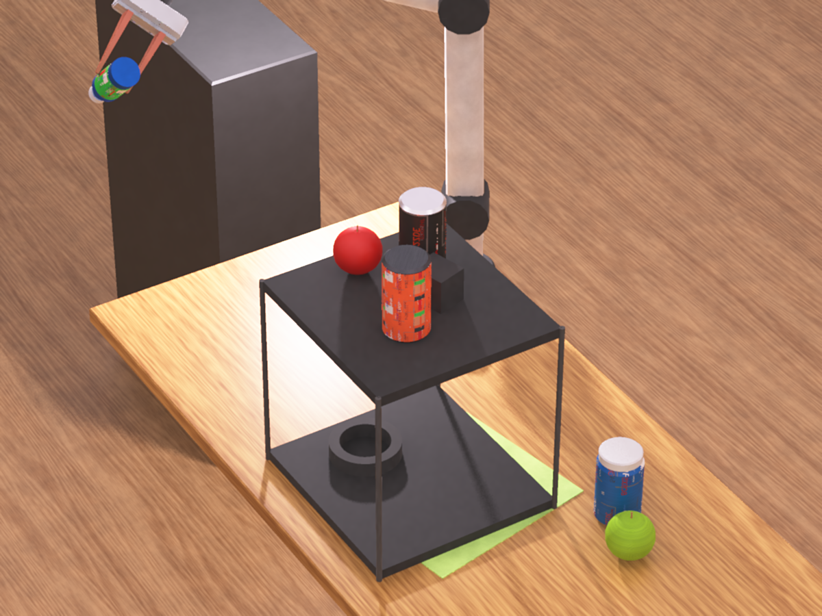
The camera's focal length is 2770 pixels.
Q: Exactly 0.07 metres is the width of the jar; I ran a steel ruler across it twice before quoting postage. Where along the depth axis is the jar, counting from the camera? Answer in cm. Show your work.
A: Physical span = 7.0 cm (from the question)
Opposite edges: (595, 480), (643, 483)
Span in pixels = sqrt((643 - 595)^2 + (483 - 480)^2) = 48 px
Depth = focal length * physical span / span in pixels = 2770 * 7.0 / 48 = 404.0 cm
